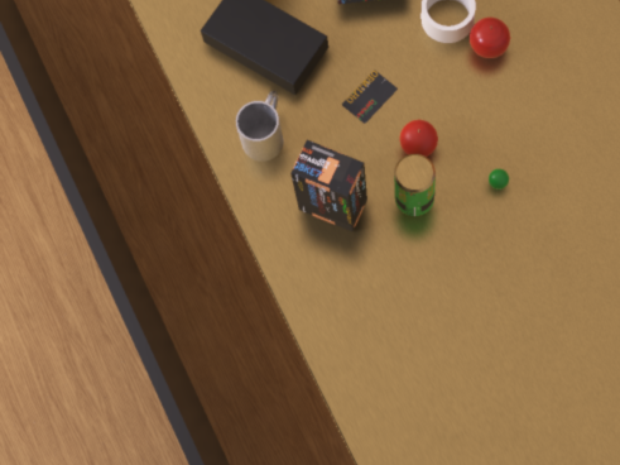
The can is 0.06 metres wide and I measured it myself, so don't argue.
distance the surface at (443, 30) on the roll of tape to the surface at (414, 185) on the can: 0.3 metres
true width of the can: 0.06 metres
